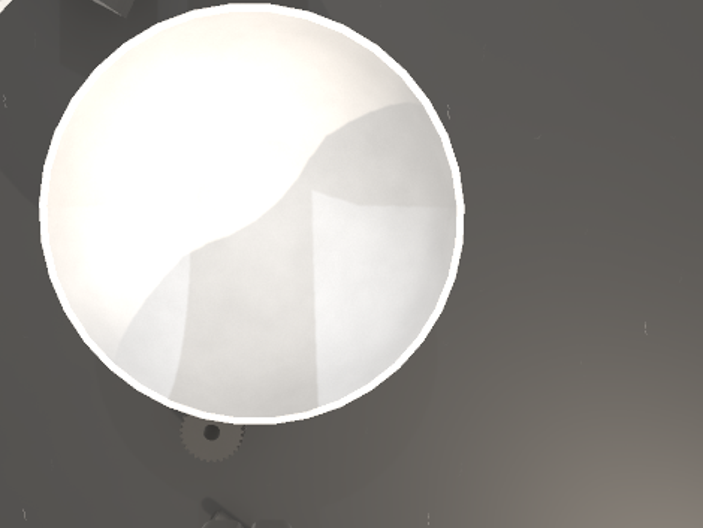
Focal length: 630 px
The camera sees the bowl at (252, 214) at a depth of 31.4 cm.
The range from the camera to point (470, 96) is 31.3 cm.
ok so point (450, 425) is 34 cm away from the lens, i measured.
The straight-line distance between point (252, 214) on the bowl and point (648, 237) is 20 cm.
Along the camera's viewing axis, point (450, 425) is 34 cm out.
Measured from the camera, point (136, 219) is 29.4 cm away.
